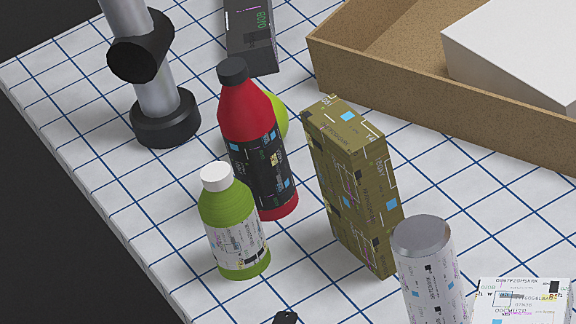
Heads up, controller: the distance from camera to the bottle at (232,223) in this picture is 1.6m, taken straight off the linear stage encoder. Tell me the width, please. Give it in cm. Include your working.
Depth = 160.0 cm (as stated)
Endpoints: (205, 229), (257, 211)
Apparent size = sqrt((257 - 205)^2 + (229 - 211)^2) = 55 px
Focal length: about 1710 px
Physical size = depth * apparent size / focal length = 160.0 * 55 / 1710 = 5.1 cm
